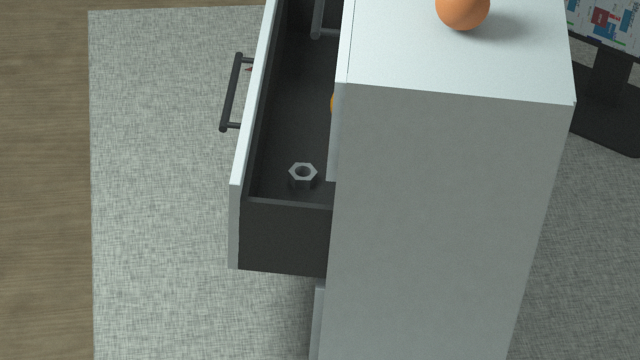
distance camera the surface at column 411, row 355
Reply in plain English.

Somewhere near 1.42 m.

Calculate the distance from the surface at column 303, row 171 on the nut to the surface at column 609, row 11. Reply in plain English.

Roughly 0.61 m.

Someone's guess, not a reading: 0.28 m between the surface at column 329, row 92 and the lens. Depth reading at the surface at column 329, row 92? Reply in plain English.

The depth is 1.63 m.

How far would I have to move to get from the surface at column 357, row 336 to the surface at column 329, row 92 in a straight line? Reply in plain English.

It's about 0.38 m.

